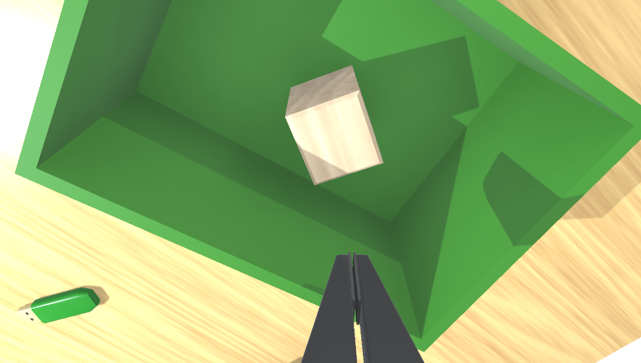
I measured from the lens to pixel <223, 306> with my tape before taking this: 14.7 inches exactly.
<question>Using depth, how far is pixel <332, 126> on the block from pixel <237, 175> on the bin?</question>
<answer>about 2.8 inches</answer>
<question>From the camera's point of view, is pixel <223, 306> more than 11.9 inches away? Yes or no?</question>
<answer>yes</answer>
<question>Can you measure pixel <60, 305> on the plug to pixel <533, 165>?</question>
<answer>about 14.6 inches</answer>
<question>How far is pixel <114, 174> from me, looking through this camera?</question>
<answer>about 8 inches</answer>
